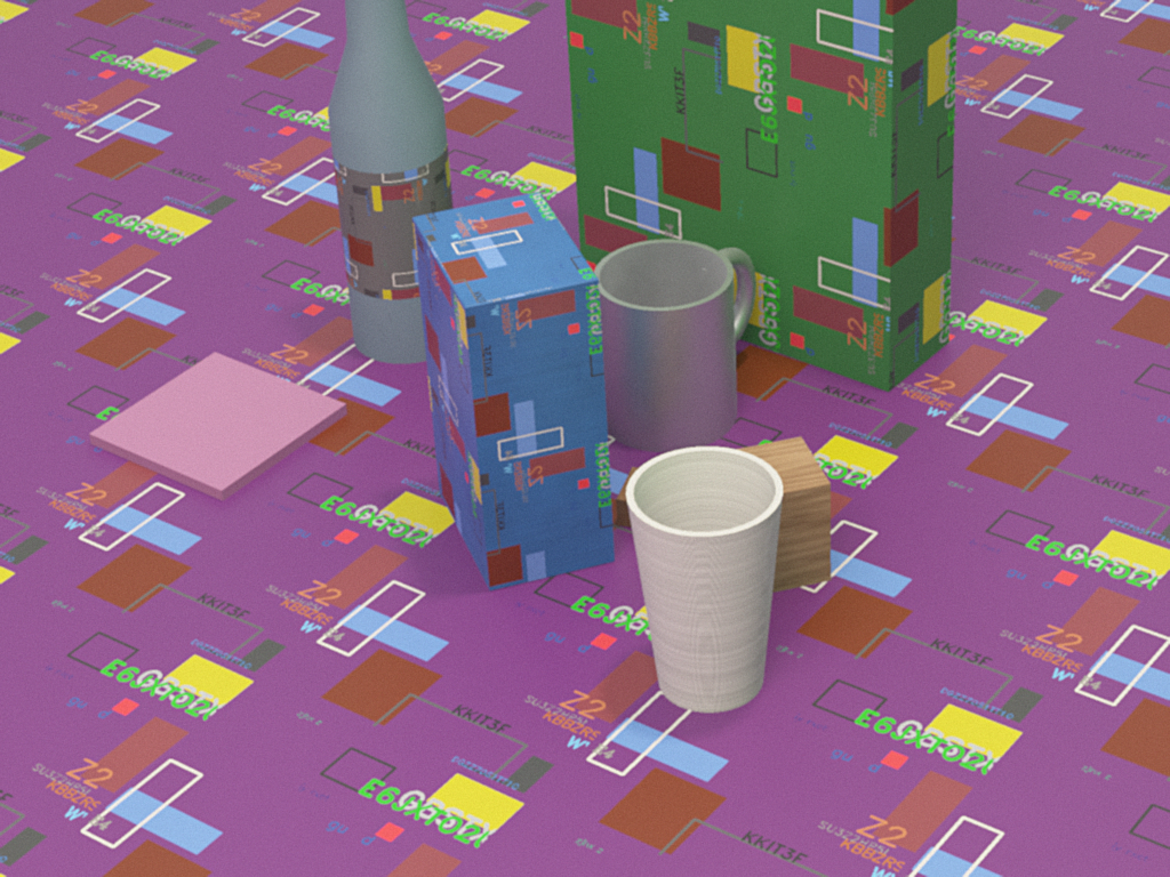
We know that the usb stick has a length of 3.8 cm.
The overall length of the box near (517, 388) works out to 18 cm.
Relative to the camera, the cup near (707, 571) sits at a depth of 118 cm.
